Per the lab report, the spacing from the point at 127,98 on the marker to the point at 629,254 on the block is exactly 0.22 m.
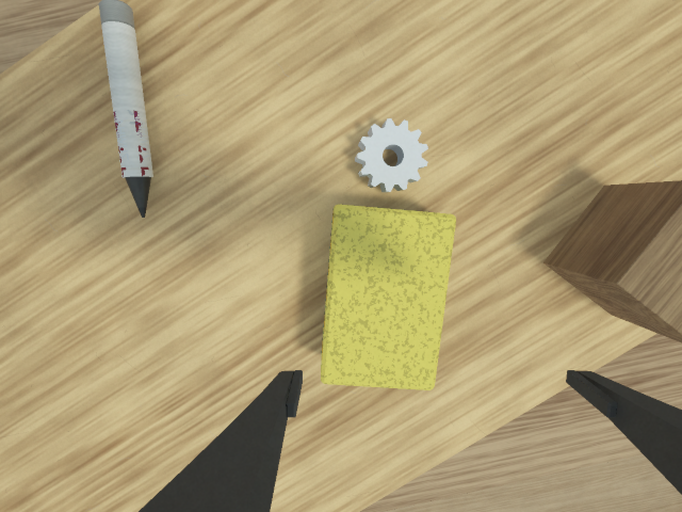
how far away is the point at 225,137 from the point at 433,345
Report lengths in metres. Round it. 0.14 m
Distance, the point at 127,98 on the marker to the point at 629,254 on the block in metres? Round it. 0.22 m
